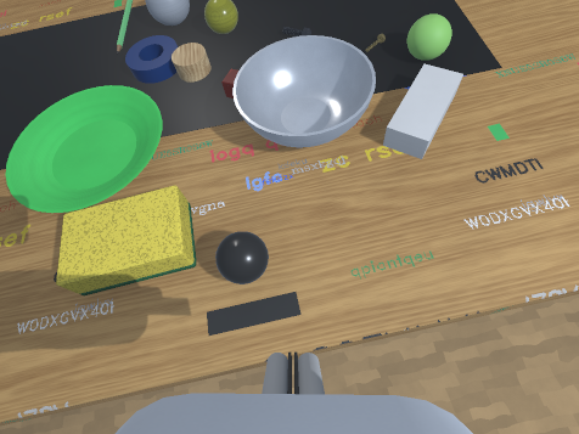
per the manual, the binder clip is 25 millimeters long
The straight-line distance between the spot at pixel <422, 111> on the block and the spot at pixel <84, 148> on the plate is 360 millimeters.
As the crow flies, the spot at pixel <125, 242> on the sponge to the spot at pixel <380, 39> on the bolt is 358 millimeters.
